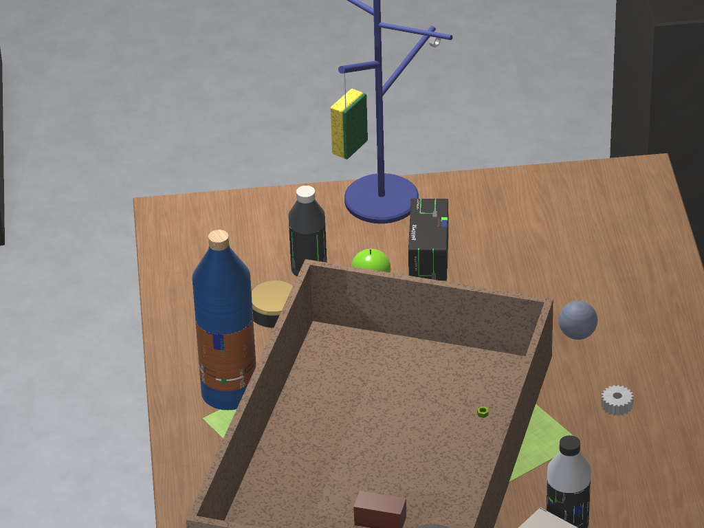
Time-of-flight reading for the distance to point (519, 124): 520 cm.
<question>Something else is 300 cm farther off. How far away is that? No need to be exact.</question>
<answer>820 cm</answer>
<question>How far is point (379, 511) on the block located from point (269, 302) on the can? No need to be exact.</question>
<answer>42 cm</answer>
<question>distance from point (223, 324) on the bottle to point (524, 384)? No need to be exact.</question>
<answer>38 cm</answer>
